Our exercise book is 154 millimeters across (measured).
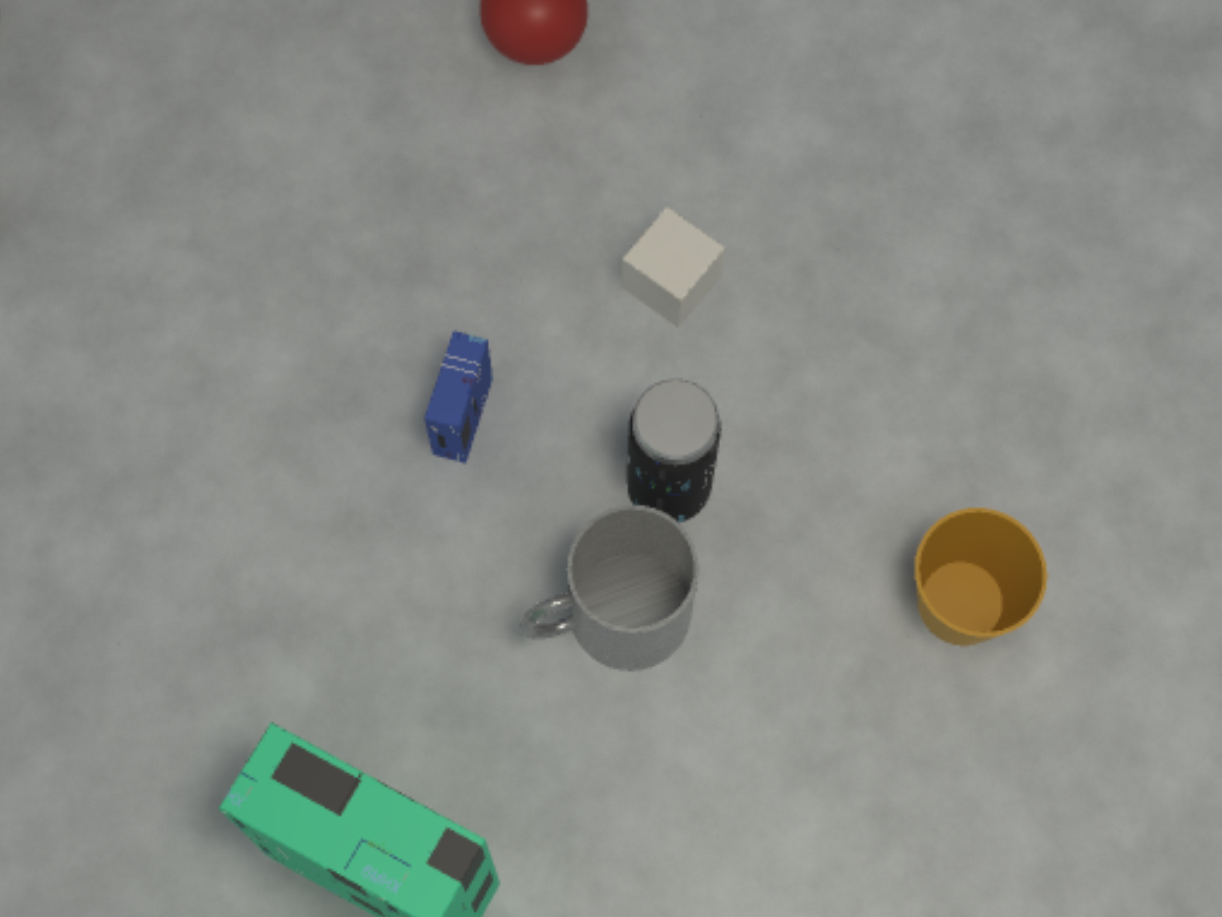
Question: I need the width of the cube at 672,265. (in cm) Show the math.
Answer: Distance from the camera ~ 150.7 cm
Edge pixels: (638, 241), (705, 291)
Size in the image = sqrt((705 - 638)**2 + (291 - 241)**2) = 84 px
Focal length ~ 2070 px
Actual size = distance from the camera * size in the image / focal length = 150.7 * 84 / 2070 = 6.1 cm
